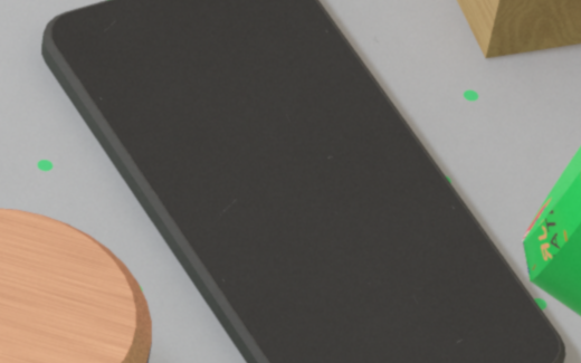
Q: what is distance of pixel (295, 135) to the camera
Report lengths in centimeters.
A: 139.8 cm
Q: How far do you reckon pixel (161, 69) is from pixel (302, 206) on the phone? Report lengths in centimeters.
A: 5.6 cm
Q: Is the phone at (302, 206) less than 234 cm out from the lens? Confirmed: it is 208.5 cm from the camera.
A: yes
